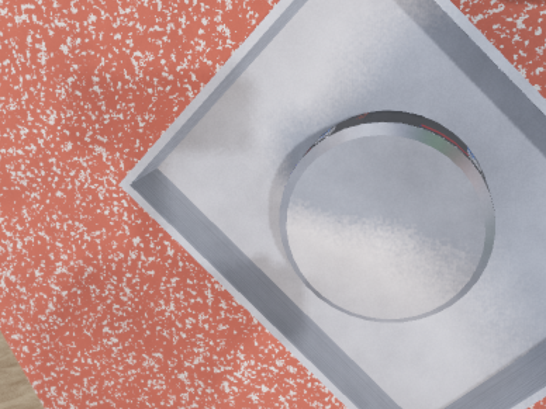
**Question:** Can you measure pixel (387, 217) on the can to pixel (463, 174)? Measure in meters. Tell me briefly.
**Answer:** ~0.033 m

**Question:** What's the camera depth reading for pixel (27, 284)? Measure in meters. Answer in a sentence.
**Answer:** It's roughly 0.334 m from the lens.

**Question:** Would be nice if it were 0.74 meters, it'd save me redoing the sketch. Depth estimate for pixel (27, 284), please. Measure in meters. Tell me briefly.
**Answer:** Roughly 0.334 m from the viewpoint.

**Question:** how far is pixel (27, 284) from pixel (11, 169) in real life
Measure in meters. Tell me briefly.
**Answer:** About 0.066 m apart.

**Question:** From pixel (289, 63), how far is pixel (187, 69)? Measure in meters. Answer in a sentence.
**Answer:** They're about 0.048 m apart.

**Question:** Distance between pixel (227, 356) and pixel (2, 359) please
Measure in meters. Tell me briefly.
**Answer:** Looks like 1.094 m.

